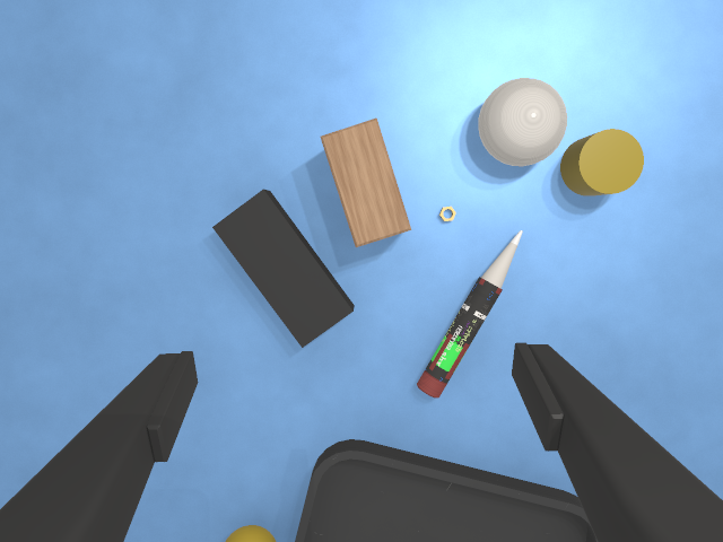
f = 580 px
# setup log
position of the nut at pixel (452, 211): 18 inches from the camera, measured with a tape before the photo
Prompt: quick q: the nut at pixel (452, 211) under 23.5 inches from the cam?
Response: yes

